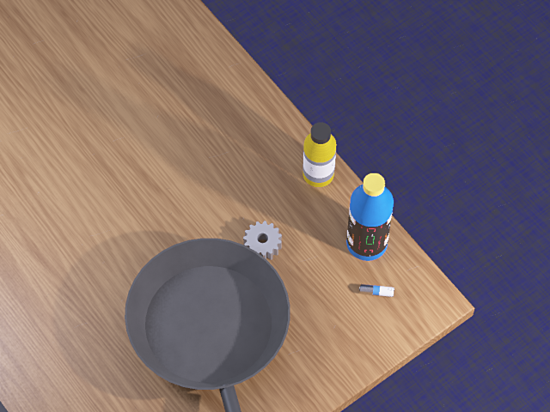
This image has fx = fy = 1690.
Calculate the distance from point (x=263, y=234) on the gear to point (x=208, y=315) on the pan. About 0.15 m
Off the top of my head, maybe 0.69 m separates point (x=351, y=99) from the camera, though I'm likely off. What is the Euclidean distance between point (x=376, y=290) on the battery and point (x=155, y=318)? About 0.33 m
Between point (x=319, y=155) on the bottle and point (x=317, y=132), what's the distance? About 0.04 m
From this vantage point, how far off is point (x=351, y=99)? About 3.74 m
